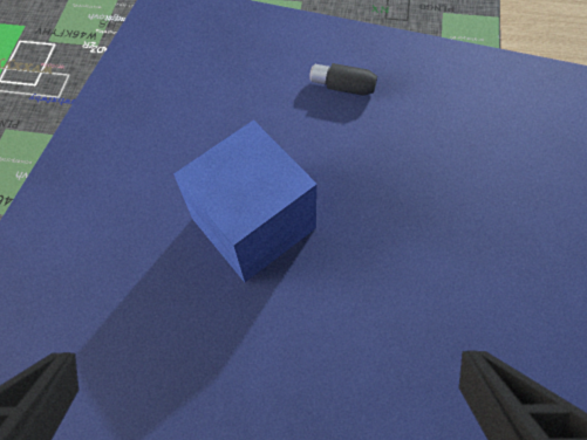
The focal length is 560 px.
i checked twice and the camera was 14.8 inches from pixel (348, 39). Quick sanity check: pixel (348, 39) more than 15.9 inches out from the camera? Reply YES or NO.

NO.

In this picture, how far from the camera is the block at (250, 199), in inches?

10.5 inches.

